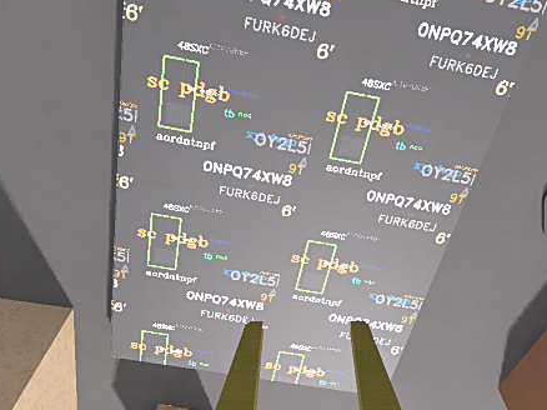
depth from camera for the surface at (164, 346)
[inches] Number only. 9.6
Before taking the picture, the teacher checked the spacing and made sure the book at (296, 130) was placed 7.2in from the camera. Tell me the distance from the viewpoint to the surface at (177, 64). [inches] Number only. 6.8
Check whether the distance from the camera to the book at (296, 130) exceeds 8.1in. nope
